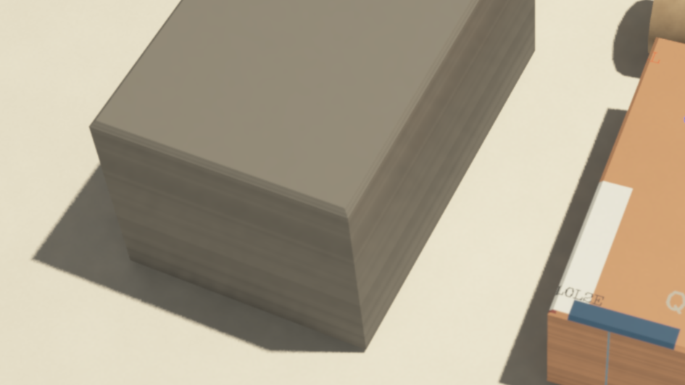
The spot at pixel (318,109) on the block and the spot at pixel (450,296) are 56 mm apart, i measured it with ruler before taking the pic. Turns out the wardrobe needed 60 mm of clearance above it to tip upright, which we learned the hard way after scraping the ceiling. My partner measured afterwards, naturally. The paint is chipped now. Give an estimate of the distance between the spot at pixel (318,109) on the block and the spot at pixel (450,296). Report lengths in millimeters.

56 mm

